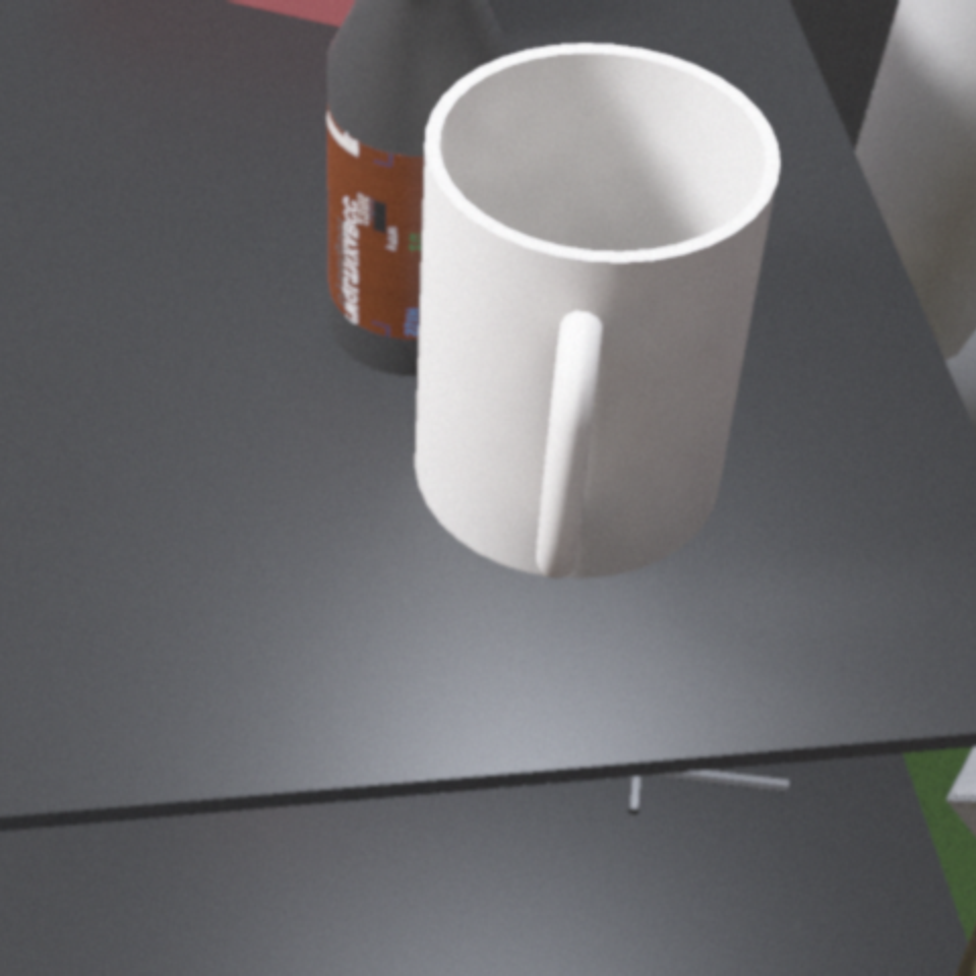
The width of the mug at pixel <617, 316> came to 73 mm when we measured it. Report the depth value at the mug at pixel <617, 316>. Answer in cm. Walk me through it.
True size = 7.3 cm (from the question)
Opposite edges: (421, 307), (750, 317)
Size in the image = √((750 − 421)² + (317 − 307)²) = 329 px
Focal length ≈ 2070 px
Depth = focal length × true size / size in the image = 2070 × 7.3 / 329 = 45.9 cm
